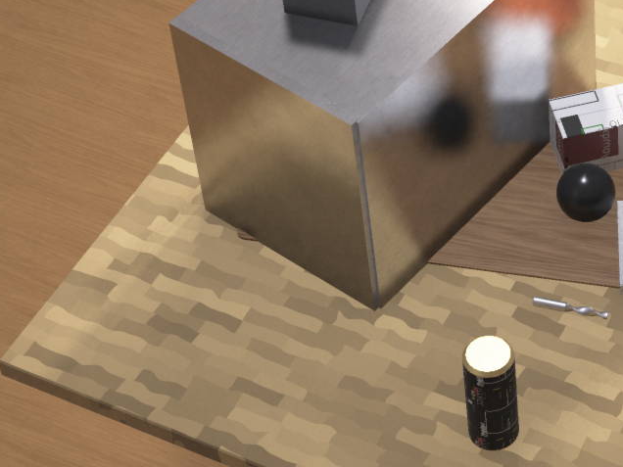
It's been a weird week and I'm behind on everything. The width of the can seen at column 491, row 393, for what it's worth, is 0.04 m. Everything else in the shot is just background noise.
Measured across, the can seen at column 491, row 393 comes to 0.04 m.
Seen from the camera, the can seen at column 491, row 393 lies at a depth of 1.94 m.
